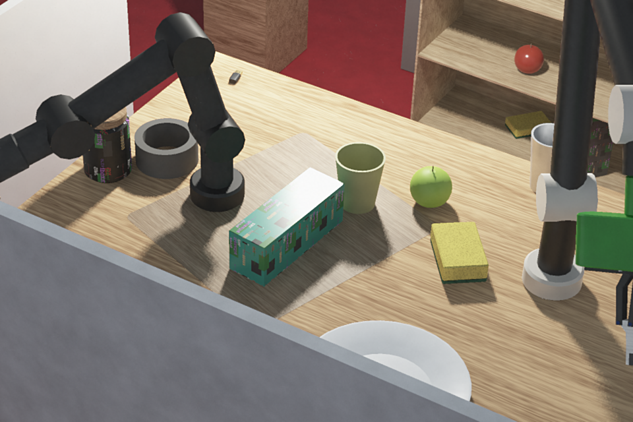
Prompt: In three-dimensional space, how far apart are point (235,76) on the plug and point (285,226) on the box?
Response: 0.51 metres

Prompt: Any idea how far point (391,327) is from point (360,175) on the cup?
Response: 0.28 metres

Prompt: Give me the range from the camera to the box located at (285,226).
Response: 2.07 metres

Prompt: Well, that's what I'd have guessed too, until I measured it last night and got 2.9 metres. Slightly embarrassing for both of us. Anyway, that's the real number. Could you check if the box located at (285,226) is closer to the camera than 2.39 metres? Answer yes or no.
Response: no

